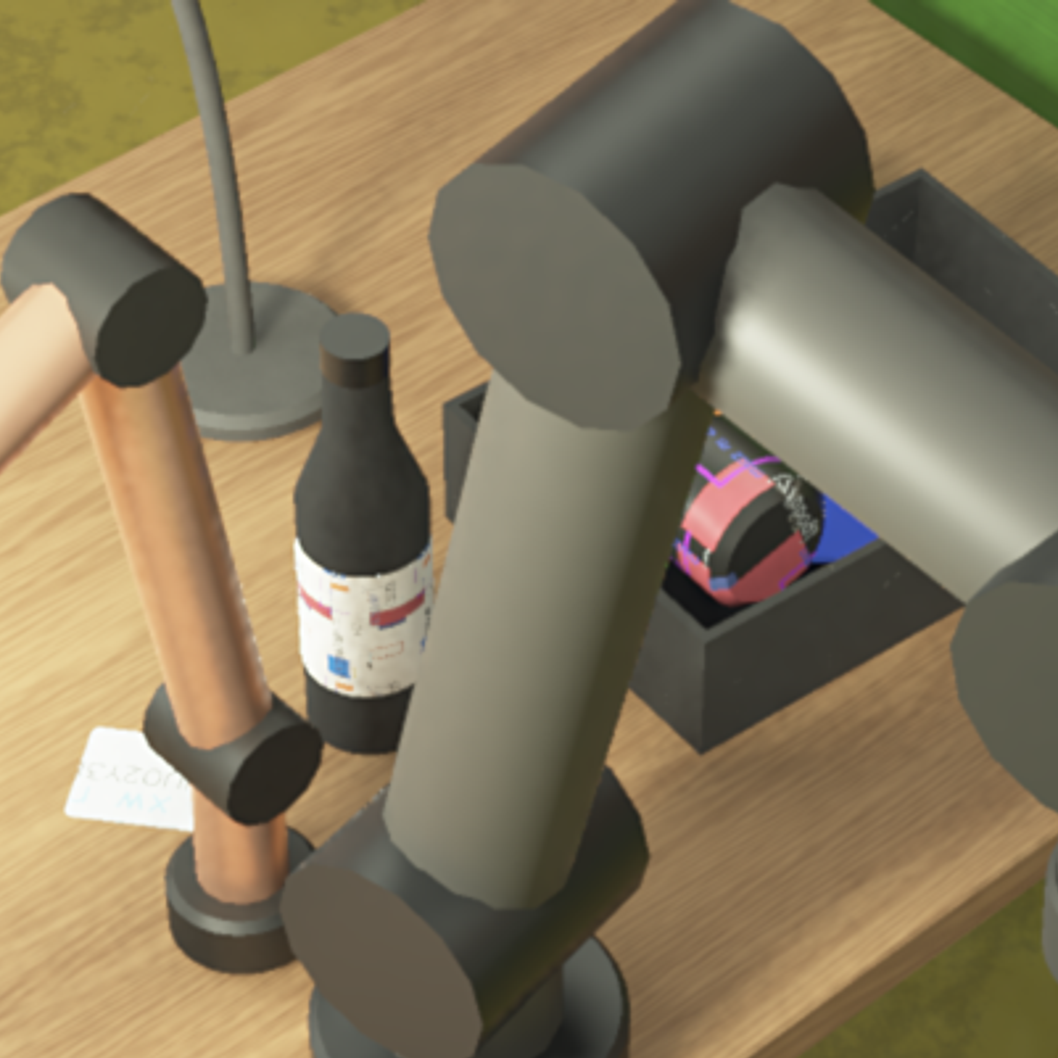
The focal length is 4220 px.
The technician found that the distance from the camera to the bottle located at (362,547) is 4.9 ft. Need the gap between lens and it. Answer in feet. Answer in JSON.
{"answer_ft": 4.9}
